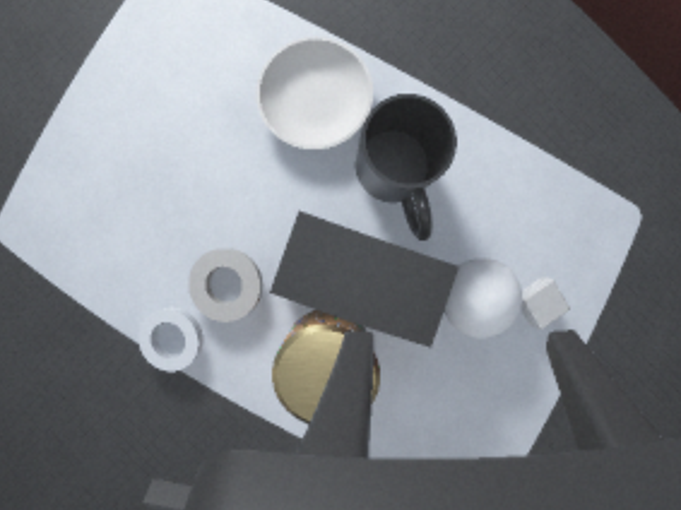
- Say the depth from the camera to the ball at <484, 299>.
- 16.4 inches.
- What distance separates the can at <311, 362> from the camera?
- 14.7 inches.
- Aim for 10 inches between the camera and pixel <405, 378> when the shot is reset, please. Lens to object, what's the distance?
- 19 inches.
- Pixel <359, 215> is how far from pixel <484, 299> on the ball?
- 5.3 inches.
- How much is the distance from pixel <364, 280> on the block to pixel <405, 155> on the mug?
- 5.6 inches.
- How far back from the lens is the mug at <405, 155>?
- 18.8 inches.
